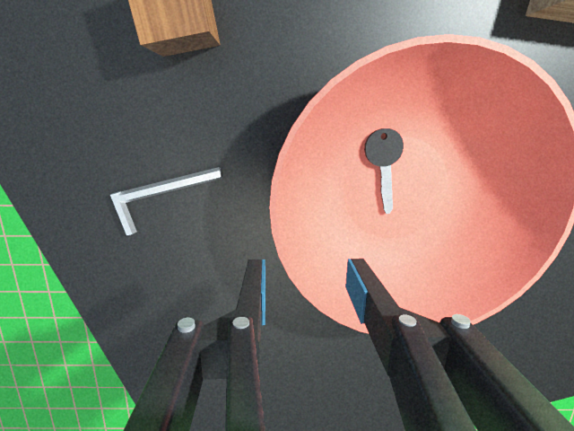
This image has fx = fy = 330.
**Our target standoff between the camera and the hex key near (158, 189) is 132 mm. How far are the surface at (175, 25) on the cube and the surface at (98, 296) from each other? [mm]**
185

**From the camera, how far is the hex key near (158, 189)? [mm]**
201

